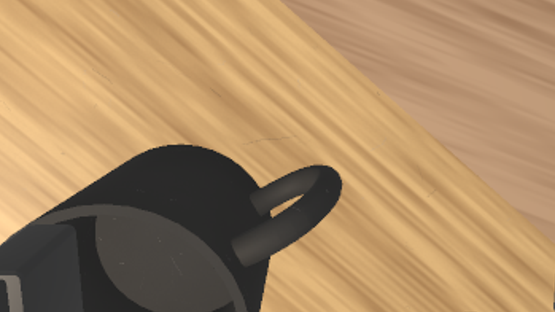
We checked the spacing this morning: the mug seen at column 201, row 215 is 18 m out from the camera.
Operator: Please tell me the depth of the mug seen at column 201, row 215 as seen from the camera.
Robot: Roughly 18 centimeters. The 18 m figure must have the wrong number or unit.
